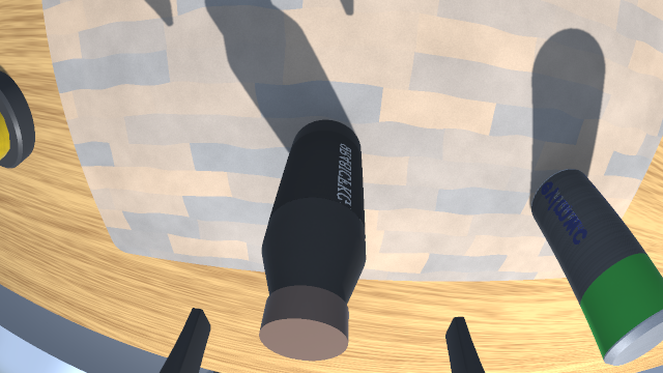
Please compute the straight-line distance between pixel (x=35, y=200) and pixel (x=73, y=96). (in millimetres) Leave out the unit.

154

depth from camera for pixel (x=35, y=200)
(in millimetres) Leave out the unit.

253

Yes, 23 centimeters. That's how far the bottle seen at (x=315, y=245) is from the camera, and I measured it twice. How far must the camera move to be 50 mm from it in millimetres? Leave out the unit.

180

